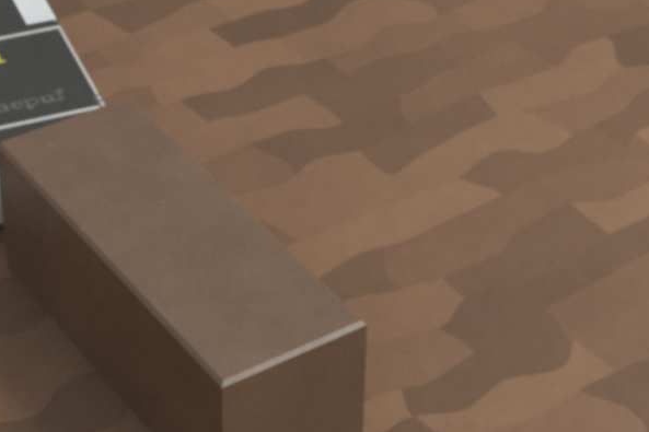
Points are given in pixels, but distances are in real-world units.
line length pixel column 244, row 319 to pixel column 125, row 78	0.178 m.
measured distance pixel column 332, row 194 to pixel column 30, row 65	0.098 m.
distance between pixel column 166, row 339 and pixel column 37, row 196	0.065 m.
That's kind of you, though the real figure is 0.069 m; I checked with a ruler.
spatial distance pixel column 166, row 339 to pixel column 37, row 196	0.069 m.
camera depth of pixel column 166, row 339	0.516 m.
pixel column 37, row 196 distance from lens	0.559 m.
